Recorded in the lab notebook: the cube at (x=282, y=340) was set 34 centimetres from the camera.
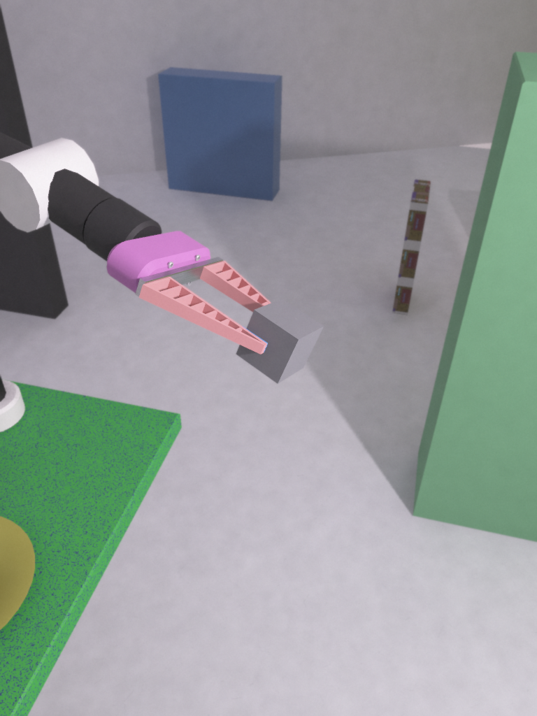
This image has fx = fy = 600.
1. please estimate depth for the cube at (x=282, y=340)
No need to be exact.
34 centimetres
